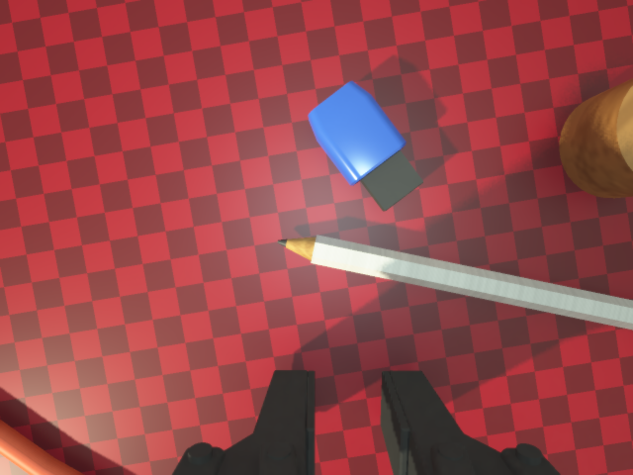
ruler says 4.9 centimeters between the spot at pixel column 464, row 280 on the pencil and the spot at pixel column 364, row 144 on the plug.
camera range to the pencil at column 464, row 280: 12.7 centimeters
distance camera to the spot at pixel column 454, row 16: 13.2 centimeters
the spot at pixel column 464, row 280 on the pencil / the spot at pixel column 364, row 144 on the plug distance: 4.9 centimeters
